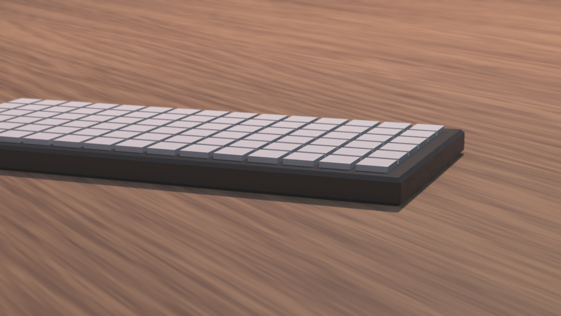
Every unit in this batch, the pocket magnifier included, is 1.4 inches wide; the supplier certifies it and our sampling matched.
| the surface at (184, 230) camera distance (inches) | 20.2 |
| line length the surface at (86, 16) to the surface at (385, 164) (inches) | 38.5 |
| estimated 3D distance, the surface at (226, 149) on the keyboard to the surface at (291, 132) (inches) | 2.4 |
